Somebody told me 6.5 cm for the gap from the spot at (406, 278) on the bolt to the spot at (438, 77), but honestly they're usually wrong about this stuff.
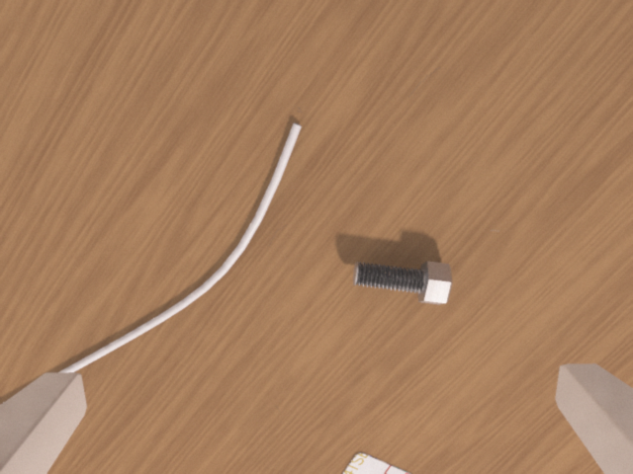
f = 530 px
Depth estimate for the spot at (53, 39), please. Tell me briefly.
About 18.8 cm.
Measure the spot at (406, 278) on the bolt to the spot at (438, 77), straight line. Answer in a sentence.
I get 7.6 cm.
